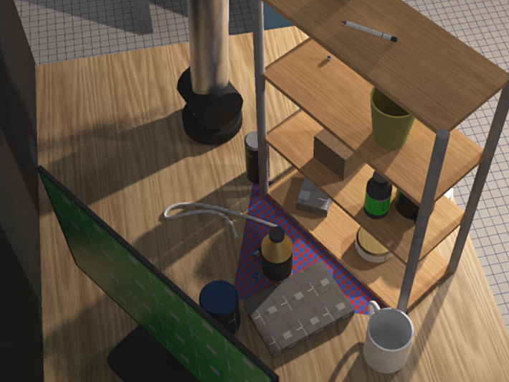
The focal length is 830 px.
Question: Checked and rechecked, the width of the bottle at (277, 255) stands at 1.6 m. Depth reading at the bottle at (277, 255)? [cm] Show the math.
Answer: 1.6 m can't be right, so I'll go by the picture.
Physical size ≈ 5.8 cm
Edge pixels: (262, 255), (292, 255)
Size in pixels = 292 - 262 = 30 px
Depth = focal length * physical size / size in pixels = 830 * 5.8 / 30 = 160.5 cm
